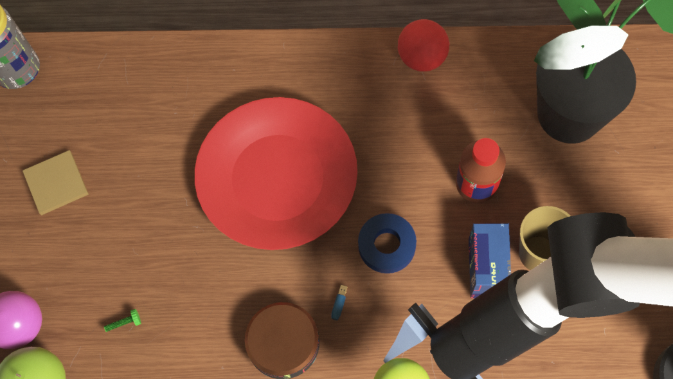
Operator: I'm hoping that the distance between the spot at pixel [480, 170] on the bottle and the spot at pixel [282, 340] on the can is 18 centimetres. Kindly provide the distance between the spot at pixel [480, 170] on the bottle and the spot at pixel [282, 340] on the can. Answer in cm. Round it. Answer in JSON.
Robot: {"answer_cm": 30}
